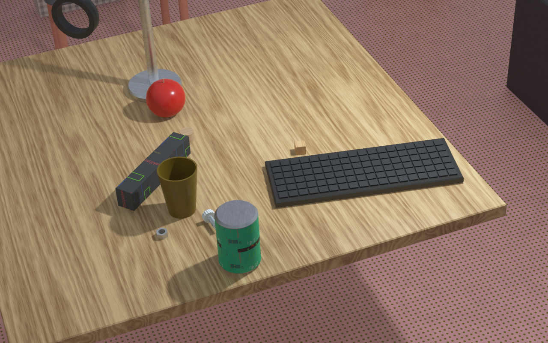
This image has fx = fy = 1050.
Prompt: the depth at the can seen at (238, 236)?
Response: It's 1.75 metres away.

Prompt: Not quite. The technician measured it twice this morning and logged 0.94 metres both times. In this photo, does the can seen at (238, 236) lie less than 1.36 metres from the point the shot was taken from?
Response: yes

